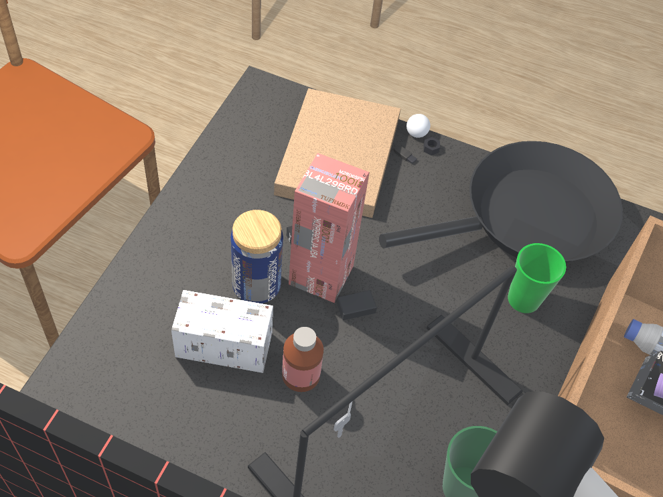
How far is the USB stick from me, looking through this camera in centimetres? The USB stick sits about 148.6 cm away.
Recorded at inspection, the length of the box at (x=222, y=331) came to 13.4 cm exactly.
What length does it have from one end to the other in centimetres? It's 13.4 cm long.
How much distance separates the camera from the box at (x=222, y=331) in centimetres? 120.4 cm.
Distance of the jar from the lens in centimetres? 121.5 cm.
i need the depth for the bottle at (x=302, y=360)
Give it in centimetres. The camera is 117.7 cm from the bottle at (x=302, y=360).
